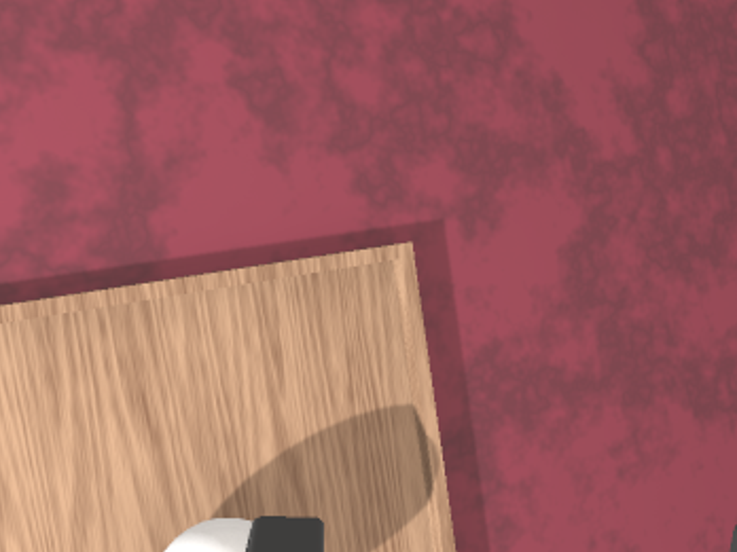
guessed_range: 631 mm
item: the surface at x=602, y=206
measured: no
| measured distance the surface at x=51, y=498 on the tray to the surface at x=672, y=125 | 348 mm |
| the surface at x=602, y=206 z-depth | 449 mm |
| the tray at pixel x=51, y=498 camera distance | 335 mm |
